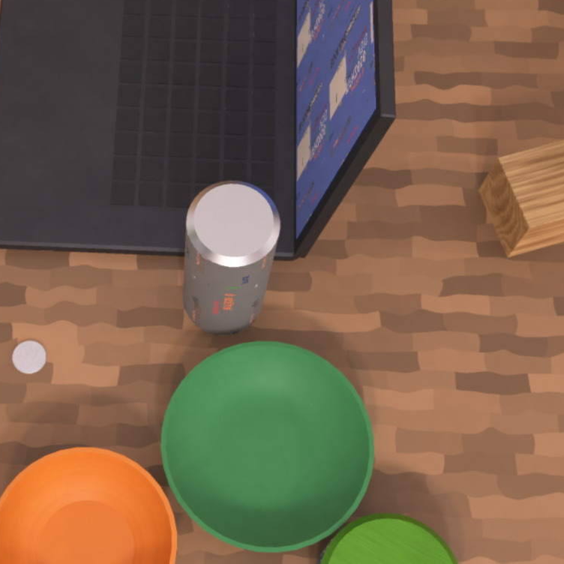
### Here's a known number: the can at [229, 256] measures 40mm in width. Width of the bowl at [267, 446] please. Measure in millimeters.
about 102 mm

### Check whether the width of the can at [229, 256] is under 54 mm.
yes

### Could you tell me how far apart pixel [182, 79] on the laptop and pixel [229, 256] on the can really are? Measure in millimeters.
about 173 mm

